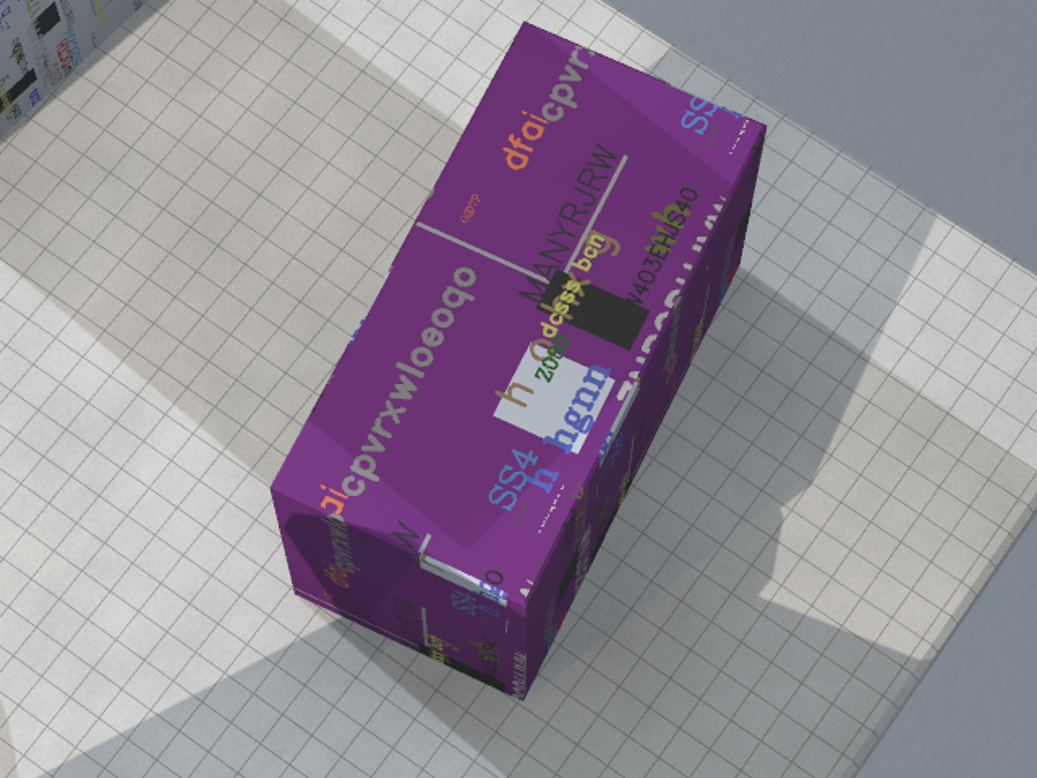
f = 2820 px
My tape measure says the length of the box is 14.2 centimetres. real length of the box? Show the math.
Real size ≈ 14.2 cm (given)
Answer: 14.2 cm
